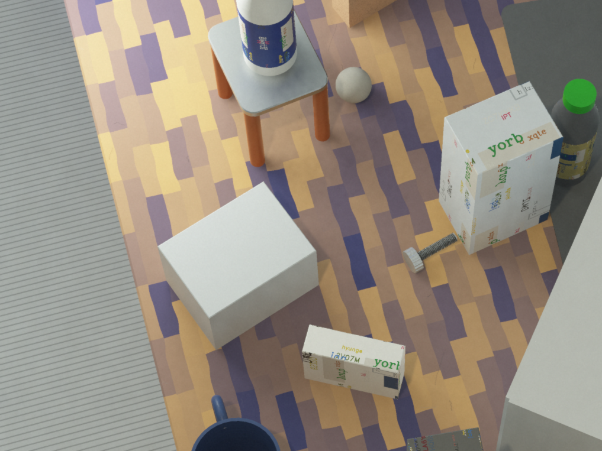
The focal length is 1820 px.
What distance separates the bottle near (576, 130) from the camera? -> ~1.69 m.
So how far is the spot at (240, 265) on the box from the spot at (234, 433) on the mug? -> ~0.16 m.
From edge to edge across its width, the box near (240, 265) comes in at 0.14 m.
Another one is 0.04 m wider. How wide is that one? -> 0.18 m.
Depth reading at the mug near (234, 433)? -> ~1.74 m.
